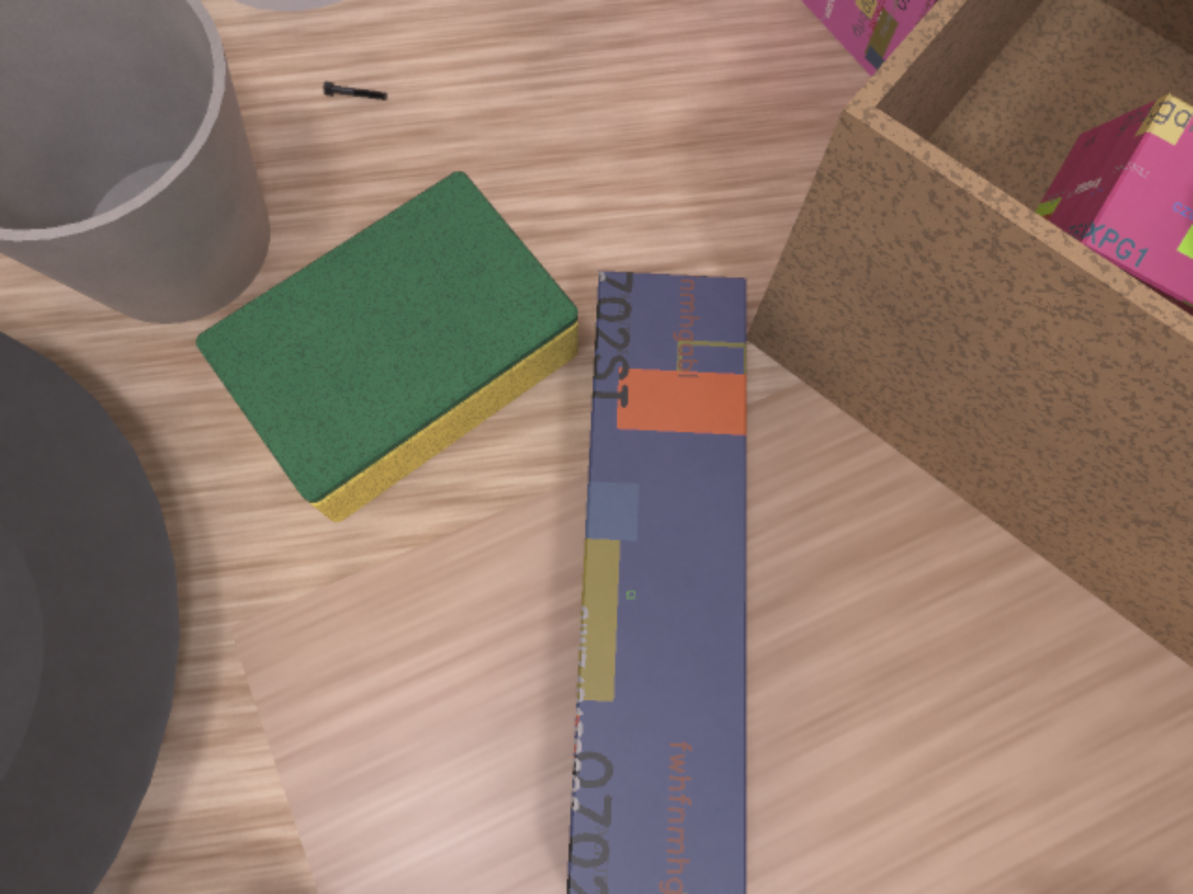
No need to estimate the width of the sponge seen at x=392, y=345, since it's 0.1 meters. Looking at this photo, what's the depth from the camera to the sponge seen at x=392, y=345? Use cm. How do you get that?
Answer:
Physical size = 10.0 cm (as stated)
Opposite edges: (260, 434), (526, 249)
Size in pixels = √((526 − 260)² + (434 − 249)²) = 324 px
Focal length ≈ 920 px
Depth = focal length × physical size / size in pixels = 920 × 10.0 / 324 = 28.4 cm
